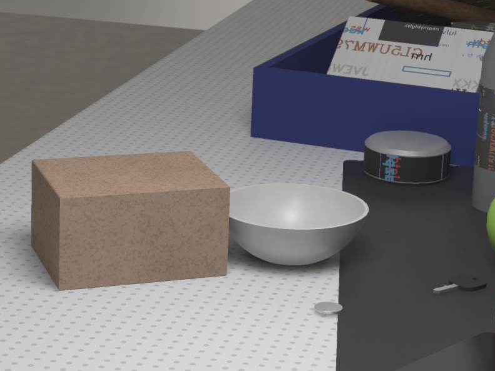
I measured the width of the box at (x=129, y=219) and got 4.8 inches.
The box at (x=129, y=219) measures 4.8 inches across.
